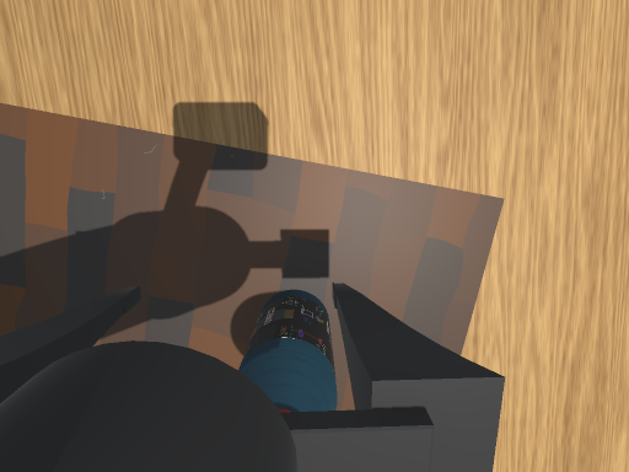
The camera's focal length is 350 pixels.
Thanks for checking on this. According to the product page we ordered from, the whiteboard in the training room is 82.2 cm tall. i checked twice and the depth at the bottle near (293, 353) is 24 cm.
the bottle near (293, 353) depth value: 24 cm
